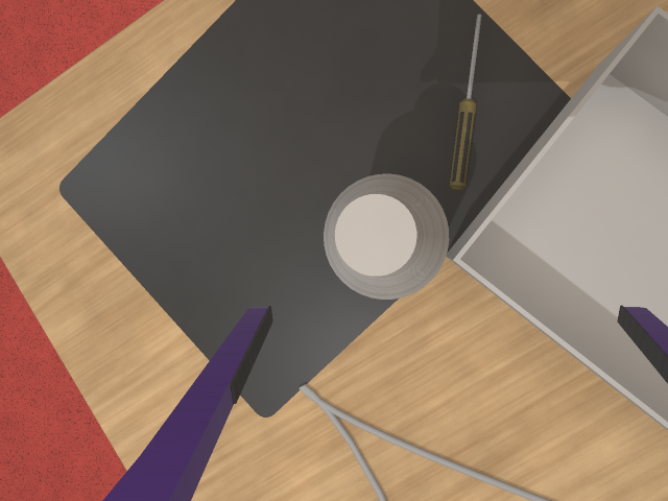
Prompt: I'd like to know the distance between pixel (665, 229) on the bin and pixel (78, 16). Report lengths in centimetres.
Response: 151.2

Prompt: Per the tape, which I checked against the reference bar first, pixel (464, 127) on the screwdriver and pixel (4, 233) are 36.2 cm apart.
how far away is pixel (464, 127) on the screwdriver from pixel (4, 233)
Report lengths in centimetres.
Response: 36.2

